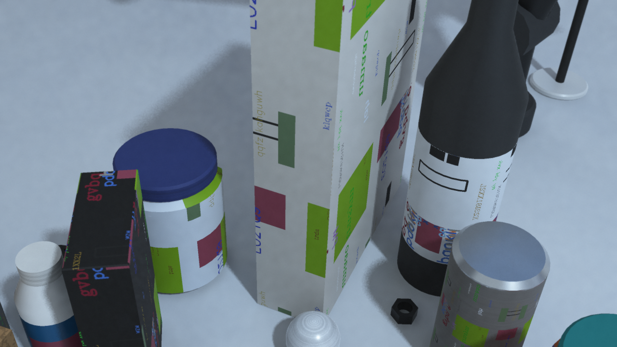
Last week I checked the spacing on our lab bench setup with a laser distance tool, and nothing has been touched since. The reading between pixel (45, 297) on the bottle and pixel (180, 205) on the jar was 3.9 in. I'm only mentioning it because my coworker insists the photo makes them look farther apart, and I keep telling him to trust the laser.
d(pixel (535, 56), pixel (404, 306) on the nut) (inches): 16.9
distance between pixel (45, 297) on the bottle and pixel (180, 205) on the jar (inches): 3.9
